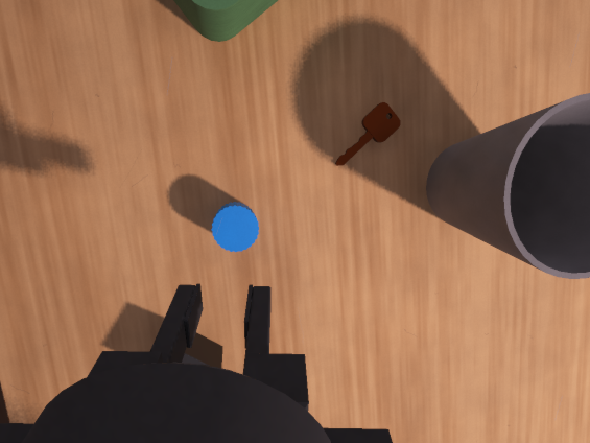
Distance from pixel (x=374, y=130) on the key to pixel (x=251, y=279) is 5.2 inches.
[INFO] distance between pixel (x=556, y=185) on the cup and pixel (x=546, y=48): 4.1 inches
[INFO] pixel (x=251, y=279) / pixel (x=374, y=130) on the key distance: 5.2 inches
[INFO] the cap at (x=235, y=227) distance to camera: 8.4 inches
